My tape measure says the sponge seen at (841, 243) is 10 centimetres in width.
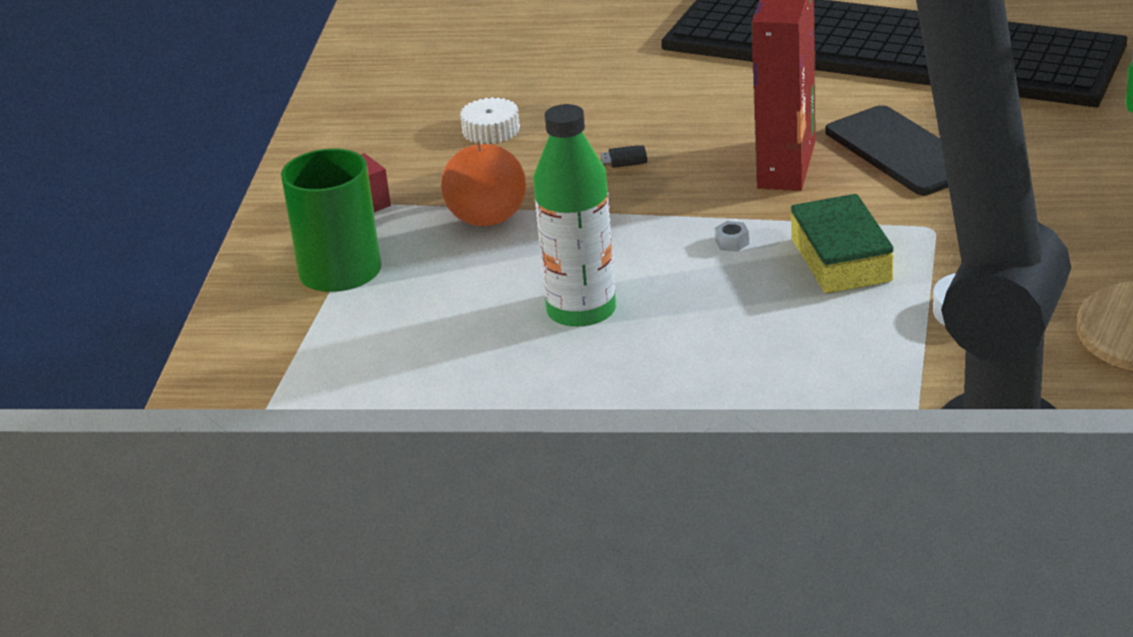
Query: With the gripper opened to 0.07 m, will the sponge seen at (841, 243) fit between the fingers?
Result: No.
